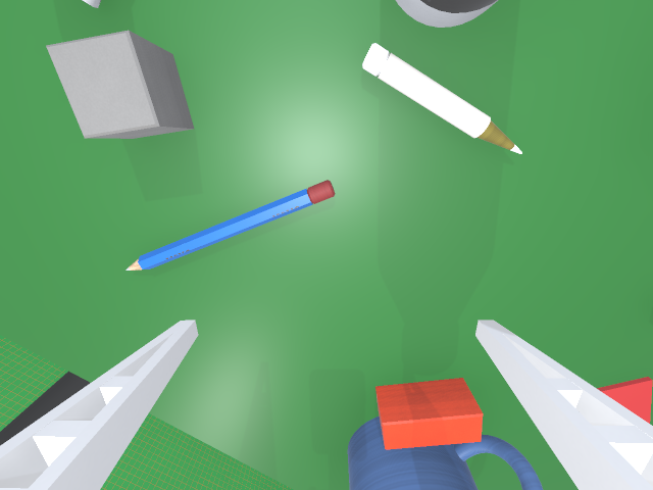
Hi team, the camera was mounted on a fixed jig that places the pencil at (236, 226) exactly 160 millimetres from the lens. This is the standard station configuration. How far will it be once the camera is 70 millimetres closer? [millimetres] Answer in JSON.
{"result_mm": 90}
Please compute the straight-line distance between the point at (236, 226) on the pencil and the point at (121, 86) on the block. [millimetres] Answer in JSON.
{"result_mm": 78}
